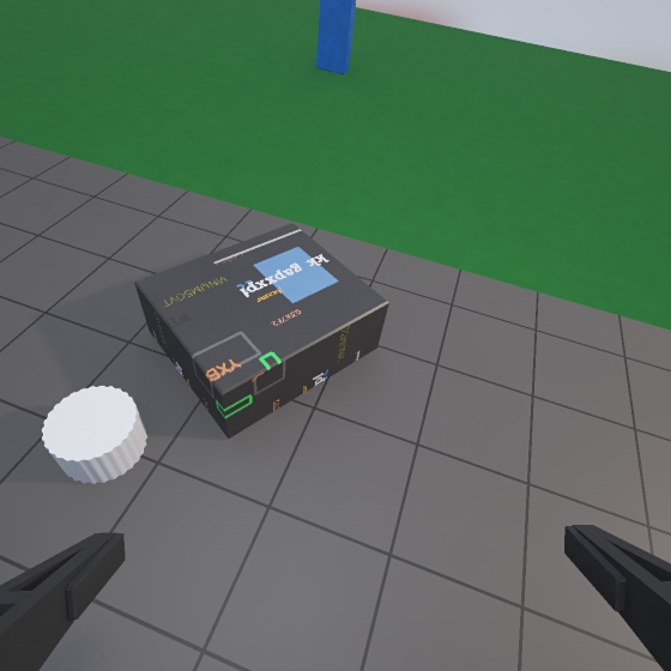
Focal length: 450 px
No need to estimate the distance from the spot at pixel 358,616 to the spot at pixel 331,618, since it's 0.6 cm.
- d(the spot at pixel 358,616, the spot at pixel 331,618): 0.6 cm
